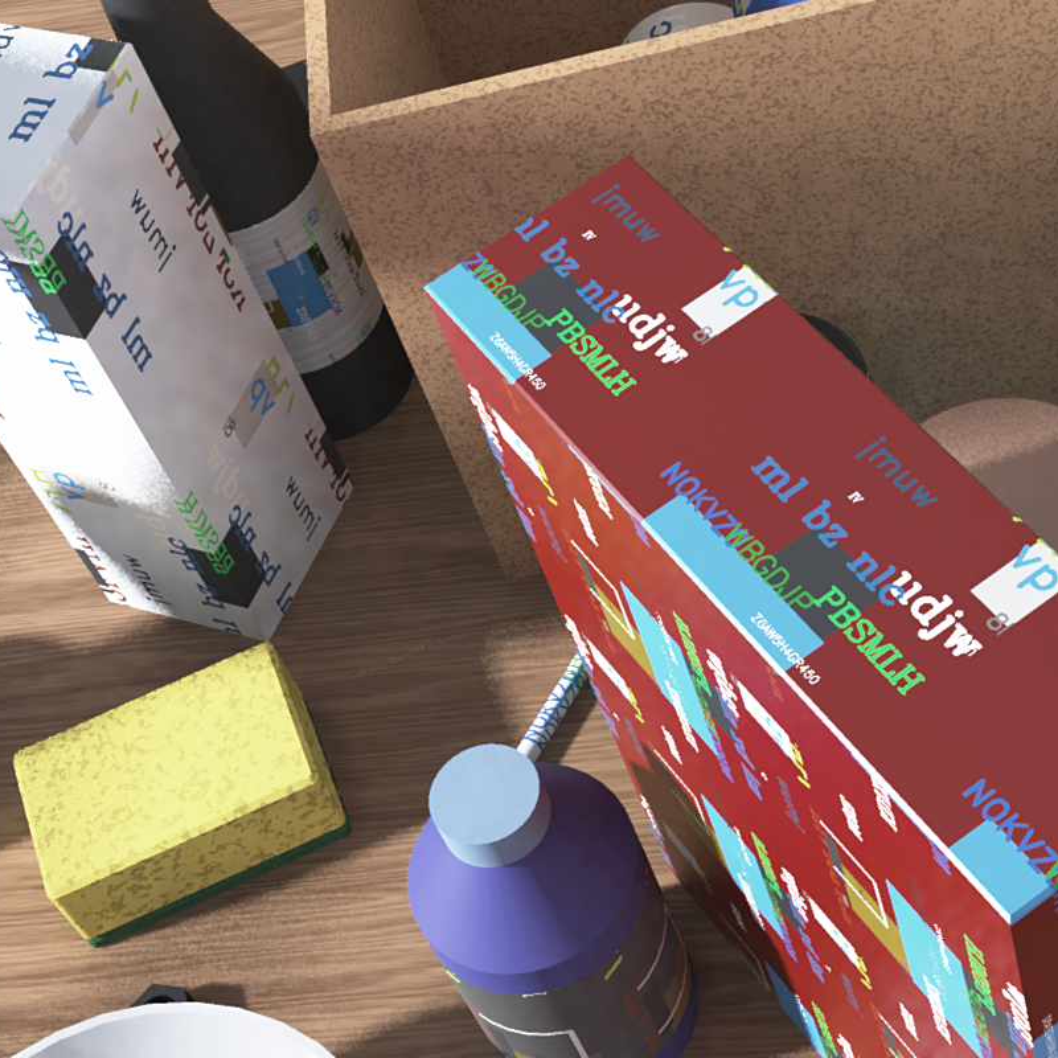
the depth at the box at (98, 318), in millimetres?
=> 722
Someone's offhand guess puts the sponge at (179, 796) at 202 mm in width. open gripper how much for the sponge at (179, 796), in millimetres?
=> 96
